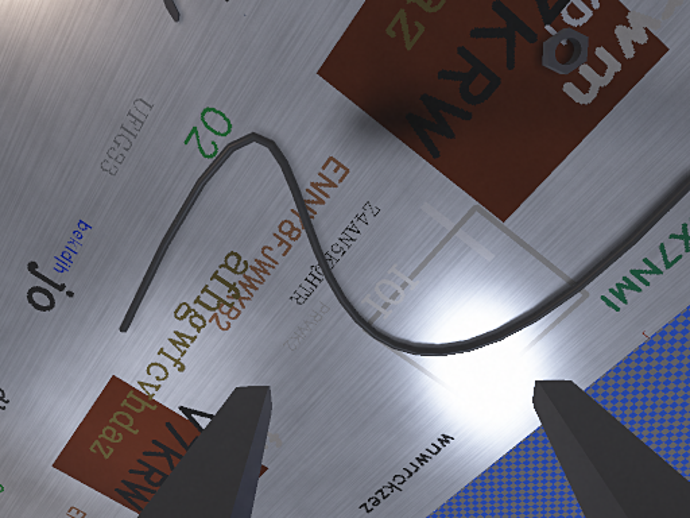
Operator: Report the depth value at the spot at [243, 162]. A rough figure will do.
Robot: 29 cm
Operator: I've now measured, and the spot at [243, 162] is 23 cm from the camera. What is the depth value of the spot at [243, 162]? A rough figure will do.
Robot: 23 cm
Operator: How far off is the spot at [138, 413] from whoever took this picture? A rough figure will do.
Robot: 30 cm
